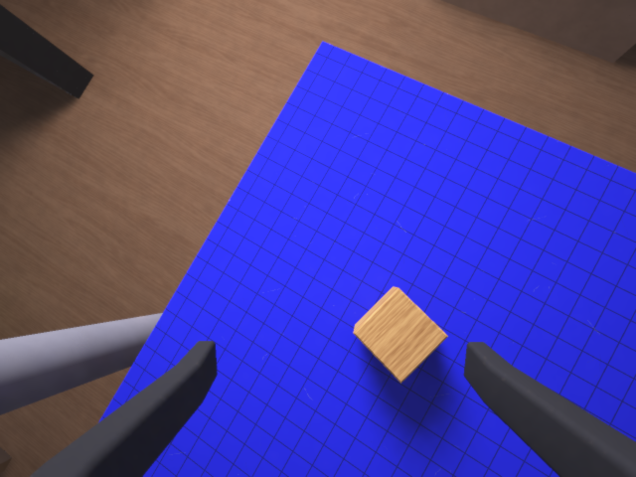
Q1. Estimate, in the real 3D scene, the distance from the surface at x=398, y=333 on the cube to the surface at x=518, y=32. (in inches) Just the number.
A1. 60.8

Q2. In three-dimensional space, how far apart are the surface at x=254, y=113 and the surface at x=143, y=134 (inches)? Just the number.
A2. 21.2

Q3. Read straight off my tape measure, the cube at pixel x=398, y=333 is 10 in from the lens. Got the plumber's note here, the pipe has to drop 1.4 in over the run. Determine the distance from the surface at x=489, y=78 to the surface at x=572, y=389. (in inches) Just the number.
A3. 51.4

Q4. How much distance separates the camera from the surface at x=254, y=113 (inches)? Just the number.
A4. 53.8

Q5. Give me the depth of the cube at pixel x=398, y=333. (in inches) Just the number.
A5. 10

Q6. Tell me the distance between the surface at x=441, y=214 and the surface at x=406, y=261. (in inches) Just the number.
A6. 2.3

